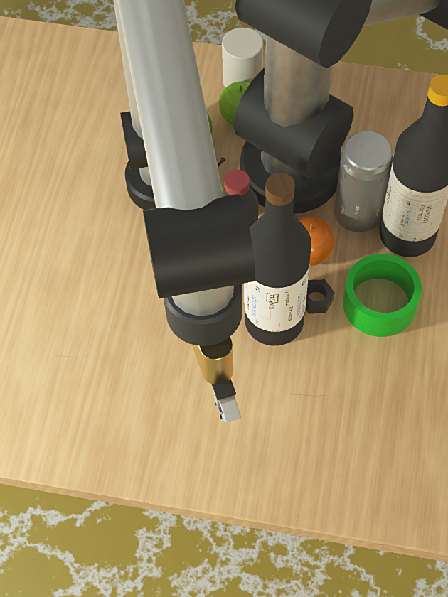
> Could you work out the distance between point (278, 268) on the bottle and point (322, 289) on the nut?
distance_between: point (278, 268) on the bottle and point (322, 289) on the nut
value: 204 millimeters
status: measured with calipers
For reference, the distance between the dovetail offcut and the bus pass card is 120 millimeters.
204 millimeters
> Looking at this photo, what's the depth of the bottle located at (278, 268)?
1176 millimeters
